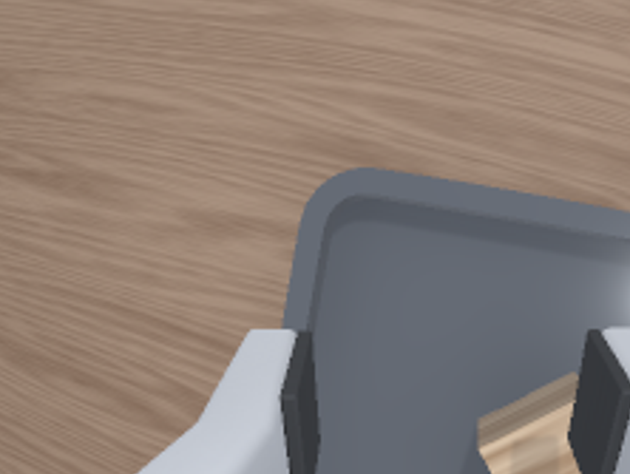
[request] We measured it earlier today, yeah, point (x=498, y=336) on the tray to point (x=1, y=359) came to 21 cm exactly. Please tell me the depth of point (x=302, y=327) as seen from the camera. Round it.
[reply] 19 cm
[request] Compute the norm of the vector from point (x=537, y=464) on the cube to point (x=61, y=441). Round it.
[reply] 19 cm
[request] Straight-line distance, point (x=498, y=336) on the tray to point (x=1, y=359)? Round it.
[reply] 21 cm
